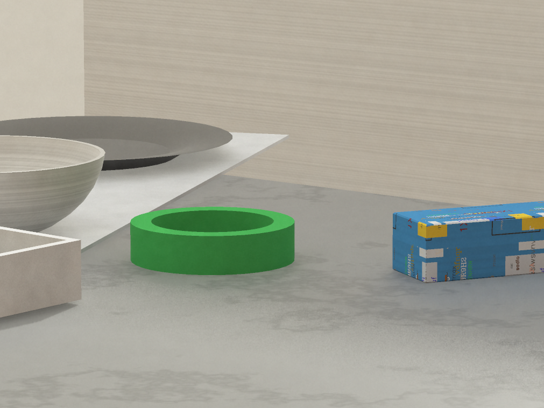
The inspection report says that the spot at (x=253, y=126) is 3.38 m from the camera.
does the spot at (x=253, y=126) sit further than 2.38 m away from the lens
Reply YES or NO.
YES
